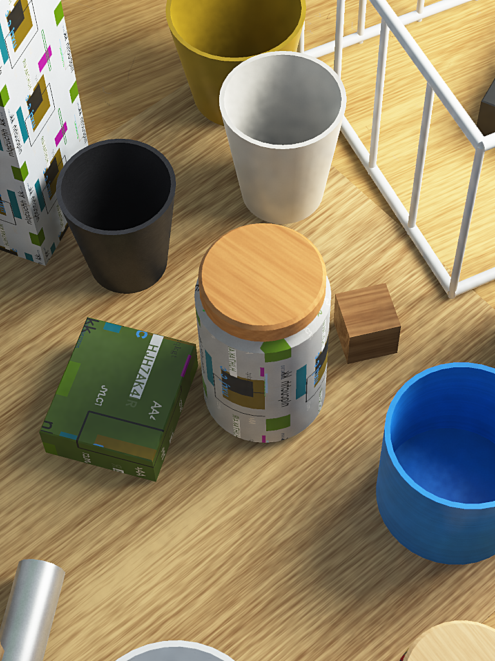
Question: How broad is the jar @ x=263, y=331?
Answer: Maybe 72 mm.

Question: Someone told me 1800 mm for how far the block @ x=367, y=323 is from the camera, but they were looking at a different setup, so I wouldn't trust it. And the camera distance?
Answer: I'd say 819 mm.

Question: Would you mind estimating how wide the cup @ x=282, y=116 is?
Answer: 72 mm

